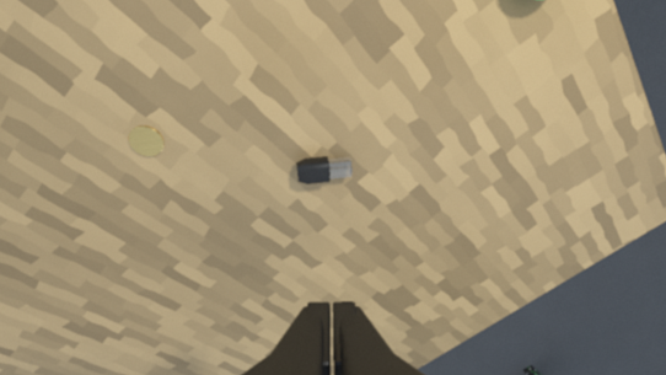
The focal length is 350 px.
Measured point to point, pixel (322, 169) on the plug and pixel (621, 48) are 20.6 centimetres apart.
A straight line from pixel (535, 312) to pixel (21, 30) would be 178.7 centimetres long.
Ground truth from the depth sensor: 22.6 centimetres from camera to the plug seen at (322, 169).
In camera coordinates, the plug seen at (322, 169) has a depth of 22.6 centimetres.
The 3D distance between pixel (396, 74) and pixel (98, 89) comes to 17.3 centimetres.
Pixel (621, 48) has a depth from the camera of 22.7 centimetres.
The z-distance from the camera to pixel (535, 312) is 150 centimetres.
